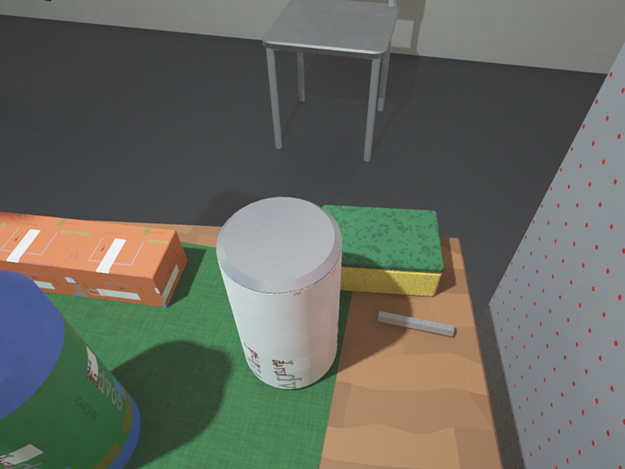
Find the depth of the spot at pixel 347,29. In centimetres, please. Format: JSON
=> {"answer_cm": 156}
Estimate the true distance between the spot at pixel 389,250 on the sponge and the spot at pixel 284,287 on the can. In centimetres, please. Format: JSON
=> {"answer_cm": 14}
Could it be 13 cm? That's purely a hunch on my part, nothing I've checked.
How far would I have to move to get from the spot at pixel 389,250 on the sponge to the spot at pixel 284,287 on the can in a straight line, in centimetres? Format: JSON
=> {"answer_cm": 14}
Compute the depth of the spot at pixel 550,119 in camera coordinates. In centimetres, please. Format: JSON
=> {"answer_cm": 196}
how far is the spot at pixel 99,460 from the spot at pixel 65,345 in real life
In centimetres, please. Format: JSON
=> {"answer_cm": 9}
